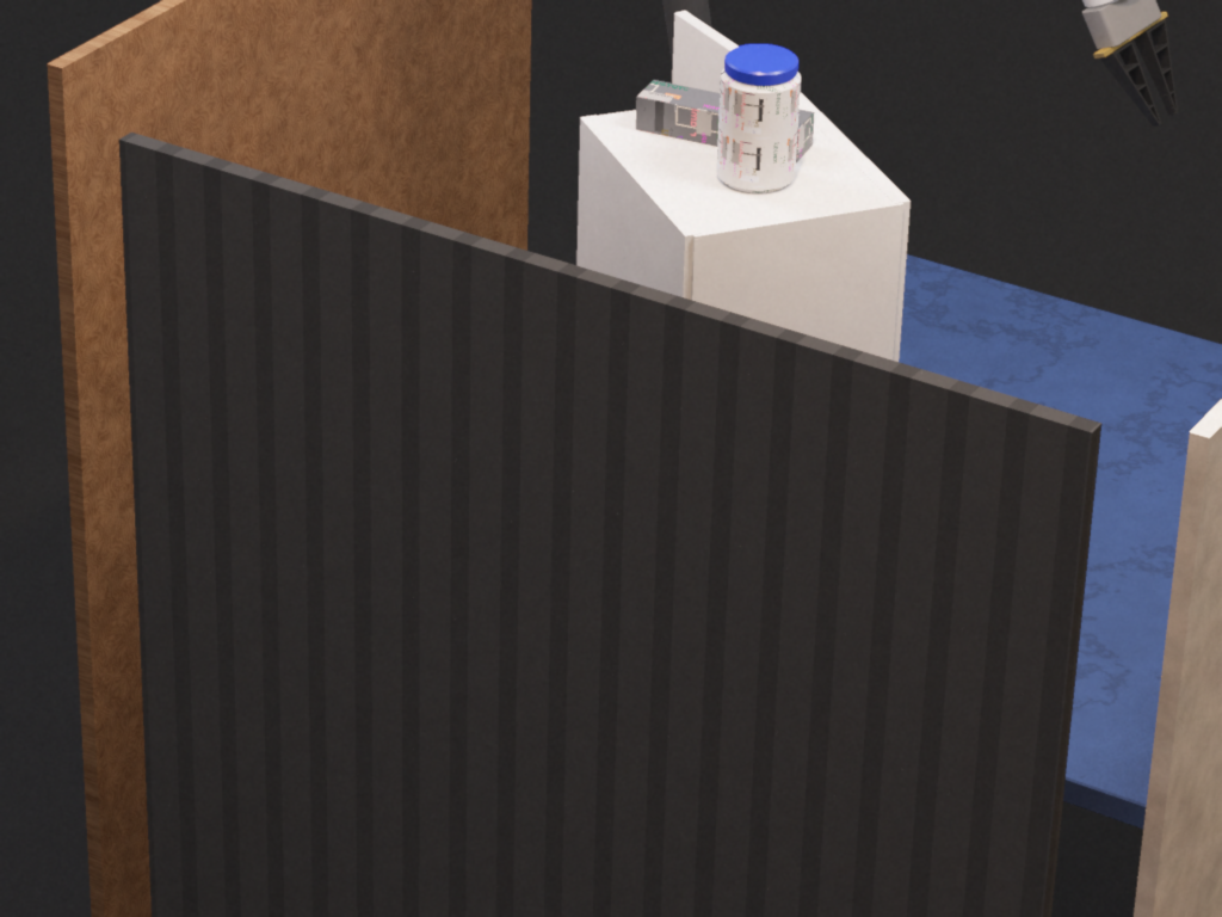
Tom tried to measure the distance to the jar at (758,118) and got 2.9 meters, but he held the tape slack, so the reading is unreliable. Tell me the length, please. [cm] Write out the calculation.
Distance ≈ 391.3 cm
Endpoints: (754, 192), (762, 44)
Apparent size = √((762 - 754)² + (192 - 44)²) = 148 px
Focal length ≈ 3860 px
Real size = distance · apparent size / focal length = 391.3 · 148 / 3860 = 15.0 cm
